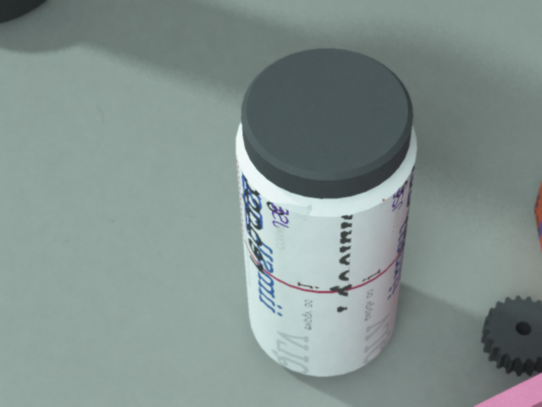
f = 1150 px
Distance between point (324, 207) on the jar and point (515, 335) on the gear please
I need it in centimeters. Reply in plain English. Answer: Straight line: 14.7 centimetres.
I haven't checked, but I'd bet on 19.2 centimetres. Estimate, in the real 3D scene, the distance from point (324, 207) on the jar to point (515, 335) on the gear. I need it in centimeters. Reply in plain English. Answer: Looks like 14.7 centimetres.
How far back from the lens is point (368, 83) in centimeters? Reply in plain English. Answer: Roughly 41.6 centimetres.
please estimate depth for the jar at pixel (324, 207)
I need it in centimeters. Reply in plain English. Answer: Roughly 40.6 centimetres from the viewpoint.
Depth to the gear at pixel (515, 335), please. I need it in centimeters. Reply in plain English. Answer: Roughly 50.9 centimetres.
